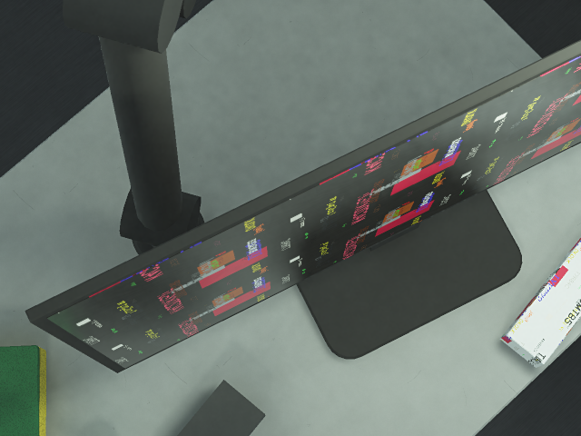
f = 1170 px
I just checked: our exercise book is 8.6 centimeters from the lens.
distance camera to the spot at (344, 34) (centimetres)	125
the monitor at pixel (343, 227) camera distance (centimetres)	92
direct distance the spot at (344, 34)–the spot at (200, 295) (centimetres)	45
